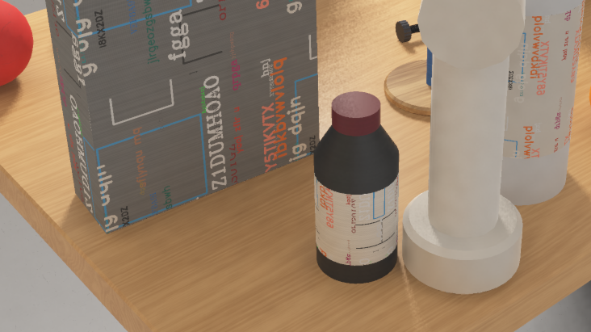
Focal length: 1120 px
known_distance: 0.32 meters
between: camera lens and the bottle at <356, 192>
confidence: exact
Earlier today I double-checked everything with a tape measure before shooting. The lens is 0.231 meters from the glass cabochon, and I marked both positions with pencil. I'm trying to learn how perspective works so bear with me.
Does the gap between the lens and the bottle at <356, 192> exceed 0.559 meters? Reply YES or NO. NO
